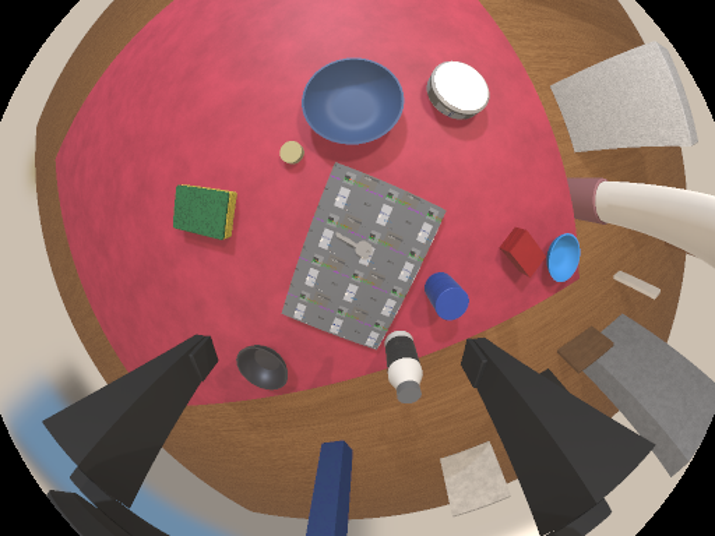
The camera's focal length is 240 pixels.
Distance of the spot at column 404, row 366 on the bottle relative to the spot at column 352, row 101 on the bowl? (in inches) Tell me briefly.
Around 14.1 inches.
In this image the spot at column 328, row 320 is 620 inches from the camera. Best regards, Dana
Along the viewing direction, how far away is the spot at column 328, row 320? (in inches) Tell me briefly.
Roughly 13.6 inches. The 620 inches figure must have the wrong number or unit.
